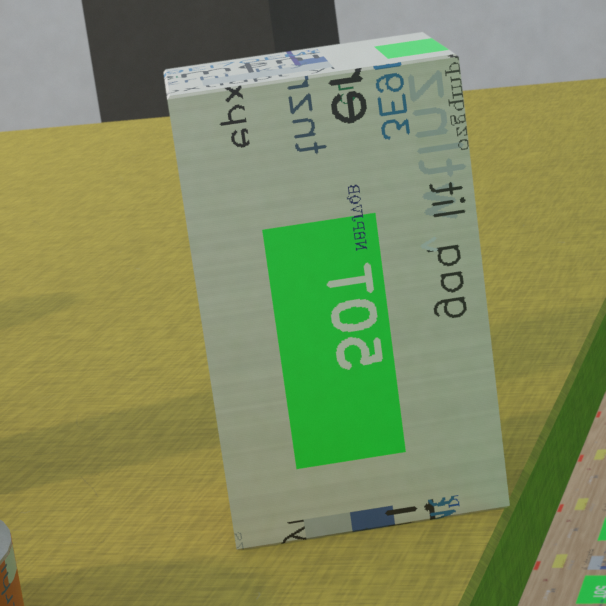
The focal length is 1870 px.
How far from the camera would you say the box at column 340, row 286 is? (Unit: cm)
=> 52.1
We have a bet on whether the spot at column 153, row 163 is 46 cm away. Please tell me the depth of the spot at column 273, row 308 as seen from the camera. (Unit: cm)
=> 52.1
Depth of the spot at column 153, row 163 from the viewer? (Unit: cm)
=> 118.9
